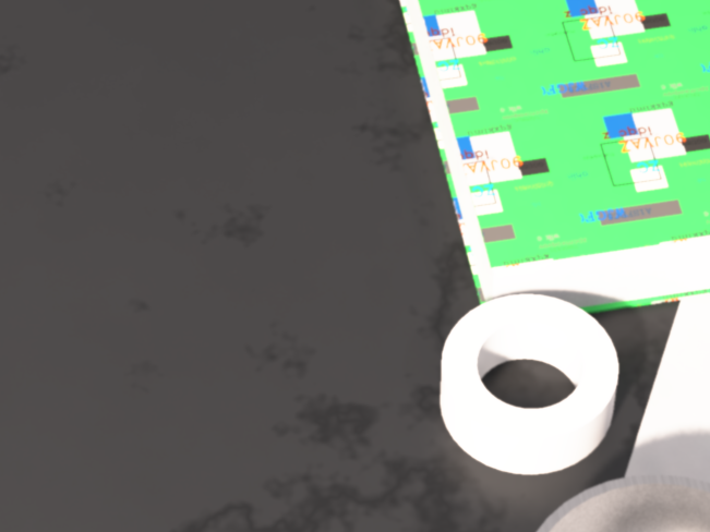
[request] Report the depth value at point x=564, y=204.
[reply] Roughly 843 mm.
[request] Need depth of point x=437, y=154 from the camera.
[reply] Roughly 896 mm.
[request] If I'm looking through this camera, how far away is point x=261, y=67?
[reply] Roughly 919 mm.
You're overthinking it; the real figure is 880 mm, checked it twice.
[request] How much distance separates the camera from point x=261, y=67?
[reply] 880 mm.
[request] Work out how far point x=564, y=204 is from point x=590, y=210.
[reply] Roughly 8 mm.
